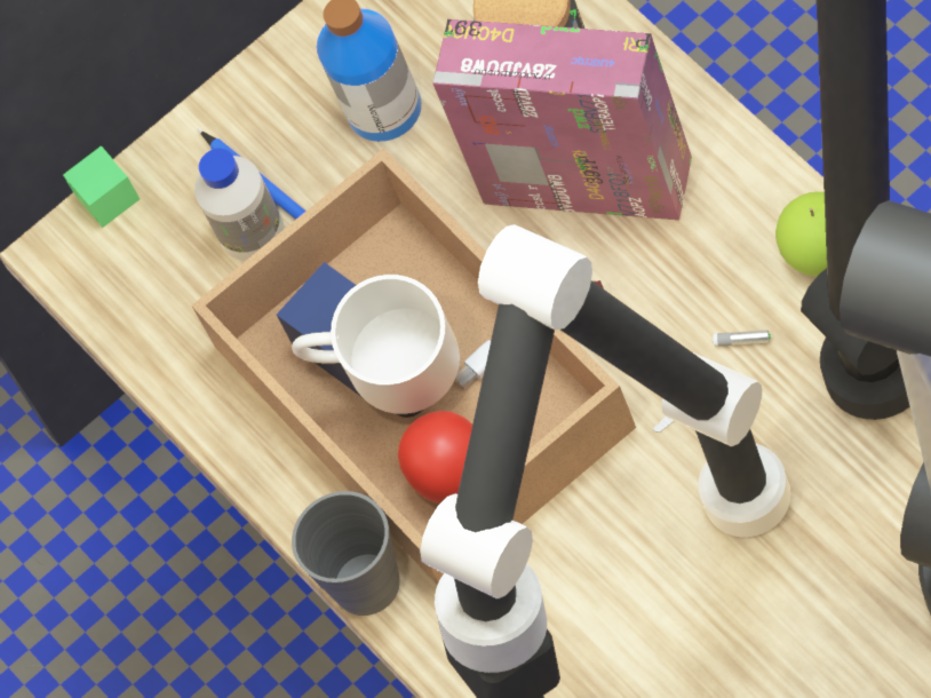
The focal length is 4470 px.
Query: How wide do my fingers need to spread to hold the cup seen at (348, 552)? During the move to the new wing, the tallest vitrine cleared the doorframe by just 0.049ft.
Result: I'd say 0.3ft.
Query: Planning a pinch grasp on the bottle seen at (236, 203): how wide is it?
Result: That'd be about 0.2ft.
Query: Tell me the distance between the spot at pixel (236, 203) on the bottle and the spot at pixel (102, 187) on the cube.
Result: Somewhere around 0.5ft.
